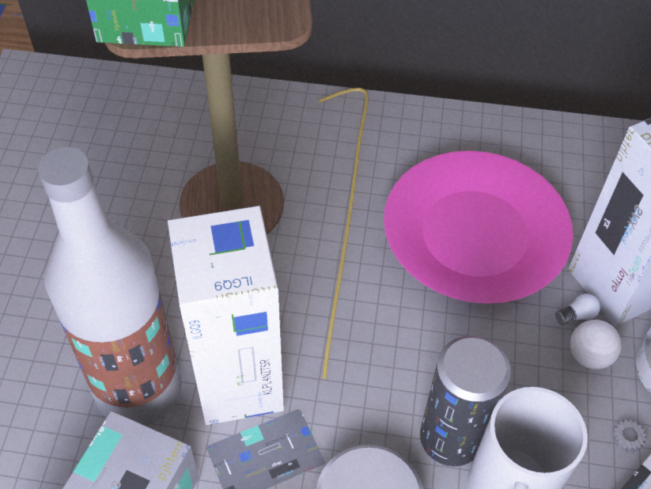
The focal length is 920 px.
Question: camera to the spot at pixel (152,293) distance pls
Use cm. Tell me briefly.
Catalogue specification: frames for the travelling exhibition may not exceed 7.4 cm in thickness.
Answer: 65.8 cm.

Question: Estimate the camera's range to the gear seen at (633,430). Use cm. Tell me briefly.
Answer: 78.3 cm.

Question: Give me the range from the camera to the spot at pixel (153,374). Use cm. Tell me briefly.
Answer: About 72.4 cm from the camera.

